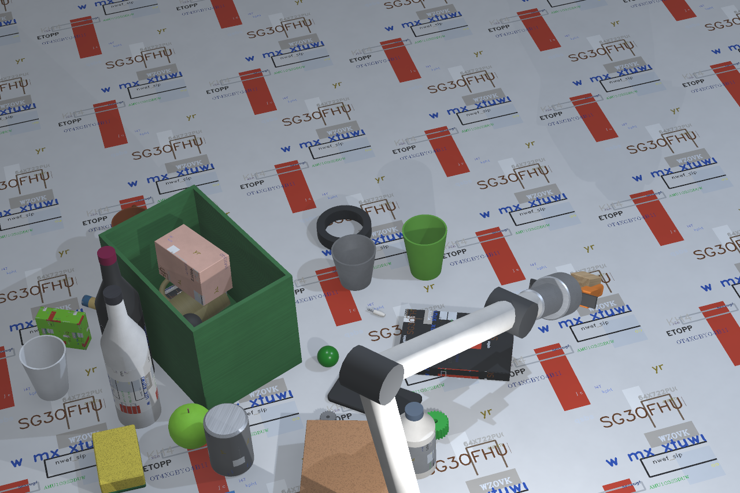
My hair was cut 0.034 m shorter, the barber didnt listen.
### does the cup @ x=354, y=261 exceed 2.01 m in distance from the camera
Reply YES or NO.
YES

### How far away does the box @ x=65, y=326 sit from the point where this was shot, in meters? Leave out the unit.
2.87

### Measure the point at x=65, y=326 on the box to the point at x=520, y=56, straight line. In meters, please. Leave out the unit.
1.18

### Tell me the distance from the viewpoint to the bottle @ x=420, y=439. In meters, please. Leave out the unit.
2.6

